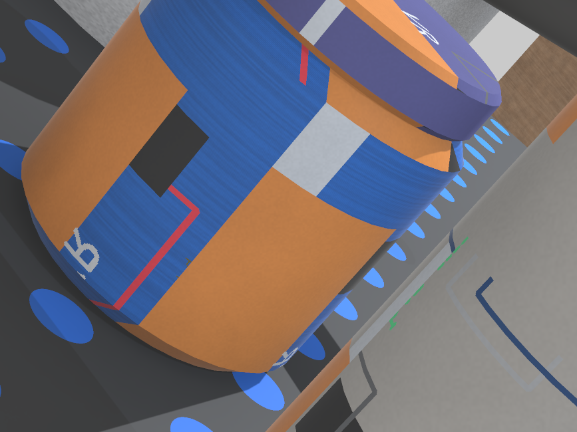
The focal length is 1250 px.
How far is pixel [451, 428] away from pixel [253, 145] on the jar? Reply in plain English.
The segment joining pixel [253, 145] on the jar and pixel [451, 428] has a length of 111 millimeters.

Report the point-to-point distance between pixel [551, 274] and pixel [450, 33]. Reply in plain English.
A string stretched from pixel [551, 274] to pixel [450, 33] would measure 162 millimeters.

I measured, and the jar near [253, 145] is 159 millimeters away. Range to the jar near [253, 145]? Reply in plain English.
The distance from the camera to the jar near [253, 145] is 159 millimeters.

